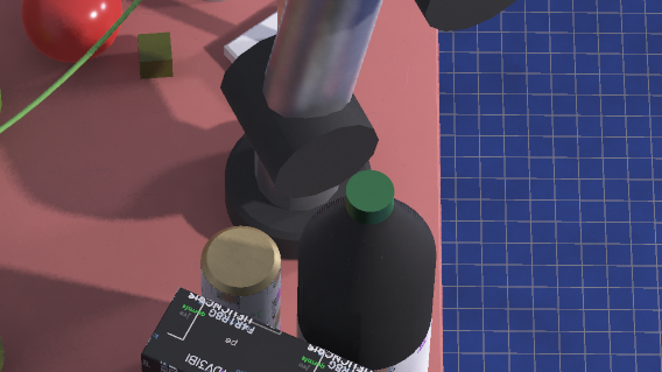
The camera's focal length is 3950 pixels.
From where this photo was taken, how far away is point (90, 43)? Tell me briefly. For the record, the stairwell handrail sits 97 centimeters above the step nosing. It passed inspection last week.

281 centimeters, roughly.

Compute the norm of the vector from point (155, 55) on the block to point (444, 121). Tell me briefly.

89 centimeters

